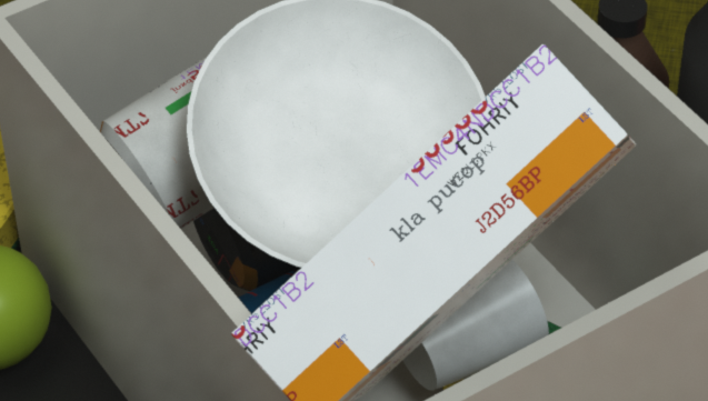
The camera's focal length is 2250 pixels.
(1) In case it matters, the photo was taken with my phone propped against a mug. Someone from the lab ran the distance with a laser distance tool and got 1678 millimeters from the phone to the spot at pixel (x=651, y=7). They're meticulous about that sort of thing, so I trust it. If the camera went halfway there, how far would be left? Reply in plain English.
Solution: That would be 839 millimeters.
